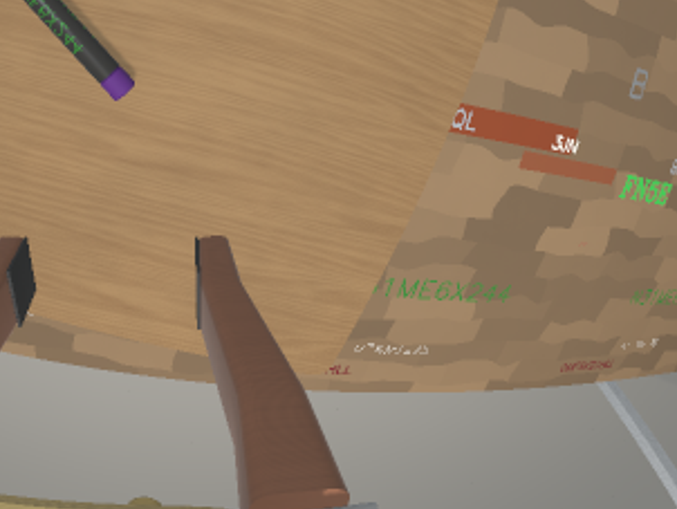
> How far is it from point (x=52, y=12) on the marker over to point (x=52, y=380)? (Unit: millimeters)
1617
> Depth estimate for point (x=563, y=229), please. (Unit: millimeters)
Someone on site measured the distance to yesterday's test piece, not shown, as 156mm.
381
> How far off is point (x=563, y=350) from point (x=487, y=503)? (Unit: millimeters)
2491
